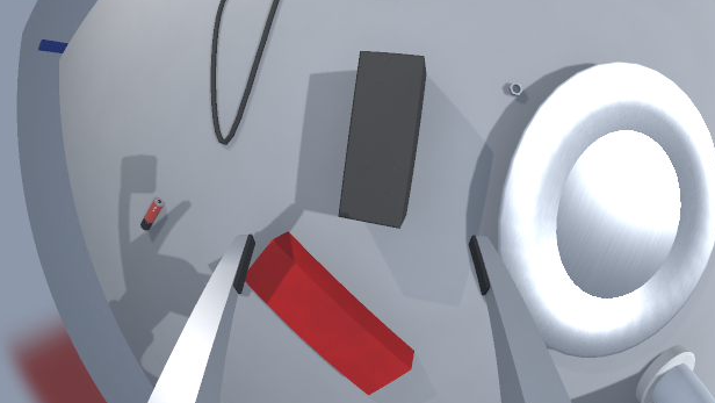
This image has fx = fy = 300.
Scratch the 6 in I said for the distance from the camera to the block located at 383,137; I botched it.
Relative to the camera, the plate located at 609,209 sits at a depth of 8 in.
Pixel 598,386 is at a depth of 8 in.
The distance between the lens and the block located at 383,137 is 7 in.
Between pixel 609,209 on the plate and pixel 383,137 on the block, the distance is 8 in.
